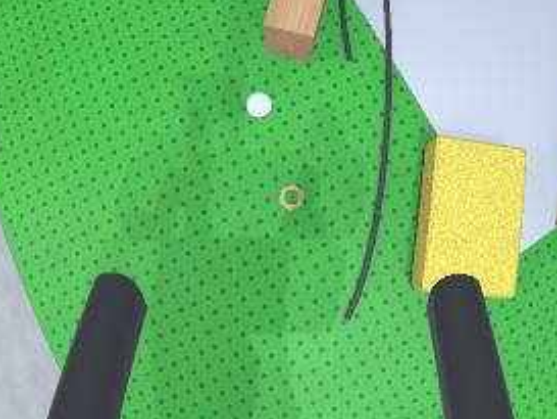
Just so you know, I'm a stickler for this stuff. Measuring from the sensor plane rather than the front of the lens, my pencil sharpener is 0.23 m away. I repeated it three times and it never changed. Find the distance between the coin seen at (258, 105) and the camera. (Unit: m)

around 0.36 m

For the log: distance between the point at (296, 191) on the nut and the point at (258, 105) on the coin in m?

around 0.069 m

